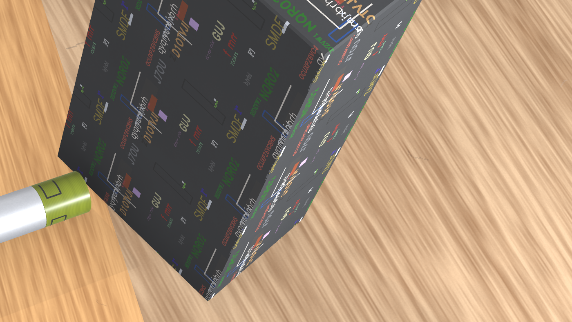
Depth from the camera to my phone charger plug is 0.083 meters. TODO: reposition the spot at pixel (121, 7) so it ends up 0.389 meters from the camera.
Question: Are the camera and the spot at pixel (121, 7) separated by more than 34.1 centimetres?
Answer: yes

